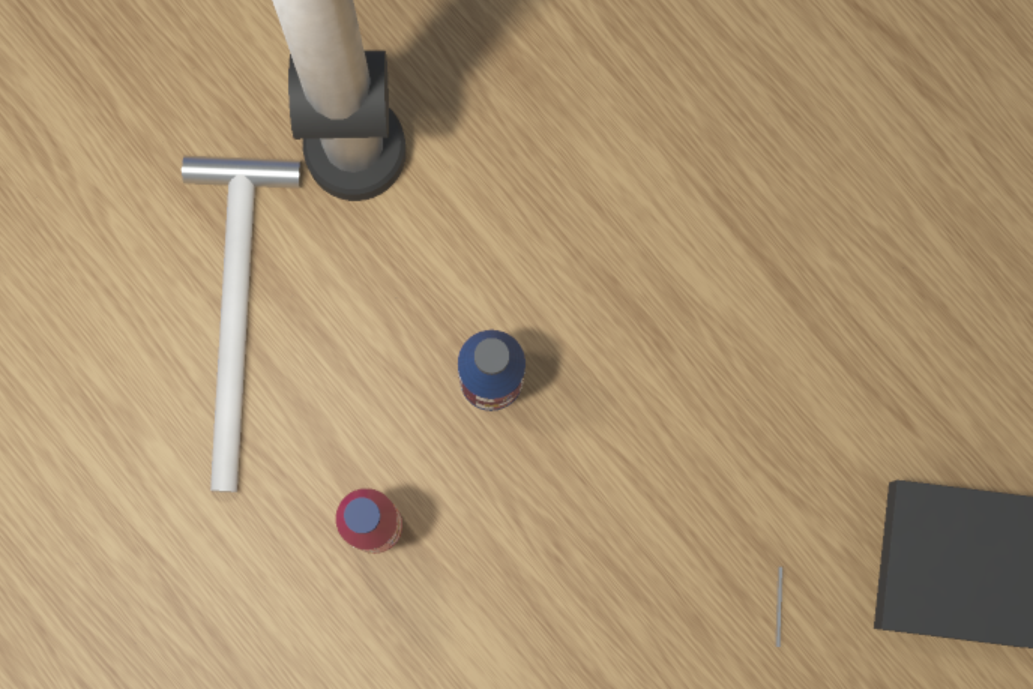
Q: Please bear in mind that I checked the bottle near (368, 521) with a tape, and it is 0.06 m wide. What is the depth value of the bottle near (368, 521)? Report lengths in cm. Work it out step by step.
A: Actual span: about 6.0 cm (your figure)
Endpoints: (344, 497), (392, 545)
Span in the image = sqrt((392 - 344)^2 + (545 - 497)^2) = 68 px
Focal length: about 1780 px
Distance = focal length * actual span / span in the image = 1780 * 6.0 / 68 = 157.1 cm
